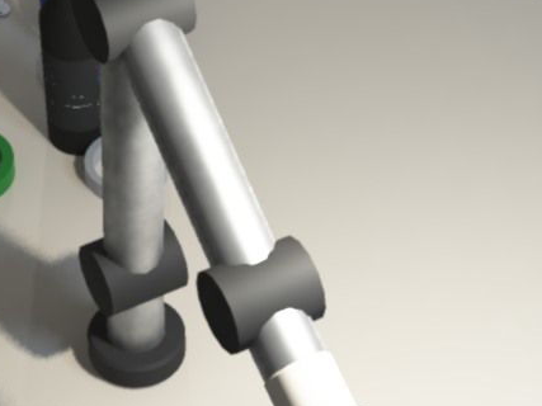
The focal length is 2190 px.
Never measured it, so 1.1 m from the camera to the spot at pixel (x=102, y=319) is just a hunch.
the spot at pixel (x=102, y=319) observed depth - 2.3 m
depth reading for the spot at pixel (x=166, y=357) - 2.27 m
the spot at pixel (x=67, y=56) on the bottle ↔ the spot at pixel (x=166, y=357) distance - 0.36 m
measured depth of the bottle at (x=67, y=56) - 2.4 m
